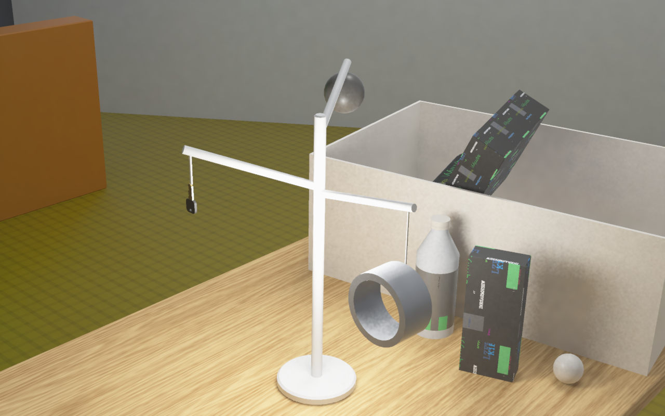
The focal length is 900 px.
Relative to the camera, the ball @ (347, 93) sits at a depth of 122 centimeters.
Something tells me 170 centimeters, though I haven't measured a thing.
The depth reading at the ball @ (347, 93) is 122 centimeters.
